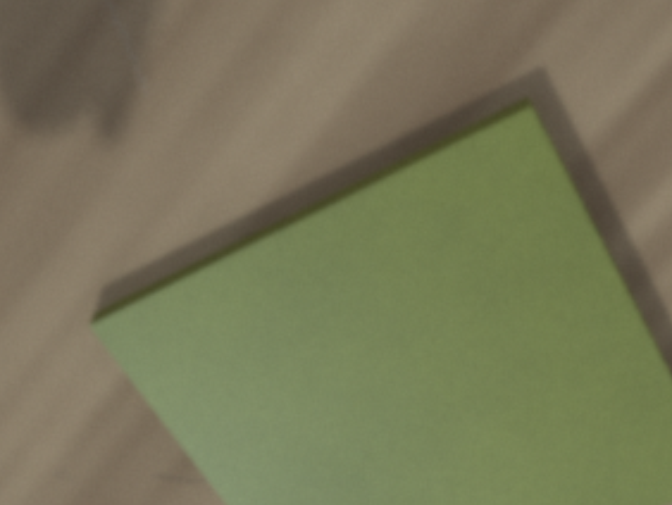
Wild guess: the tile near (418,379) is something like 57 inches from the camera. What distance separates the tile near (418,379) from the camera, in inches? Around 5 inches.
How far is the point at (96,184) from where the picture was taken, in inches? Around 4.8 inches.
